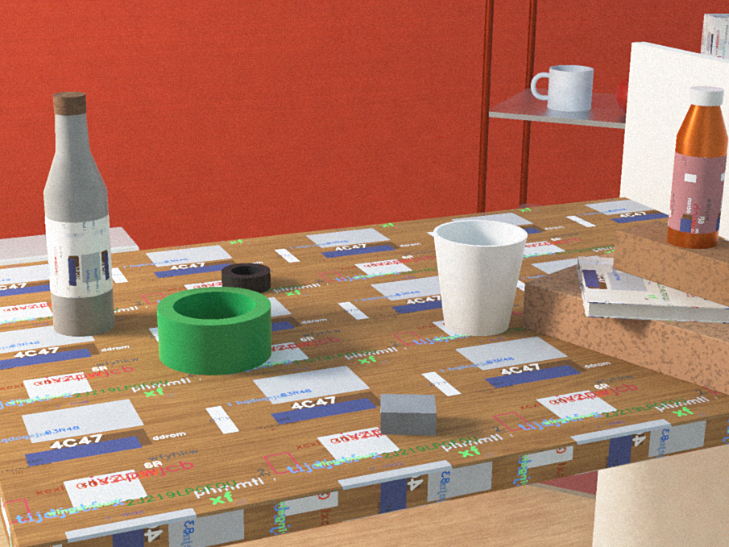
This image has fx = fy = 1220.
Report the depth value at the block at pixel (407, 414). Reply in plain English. Approximately 0.98 m.
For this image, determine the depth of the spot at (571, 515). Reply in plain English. Looks like 2.572 m.
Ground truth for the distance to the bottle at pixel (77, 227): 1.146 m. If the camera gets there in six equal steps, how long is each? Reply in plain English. That comes to 0.191 m.
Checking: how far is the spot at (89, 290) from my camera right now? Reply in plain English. The camera is 1.168 m from the spot at (89, 290).
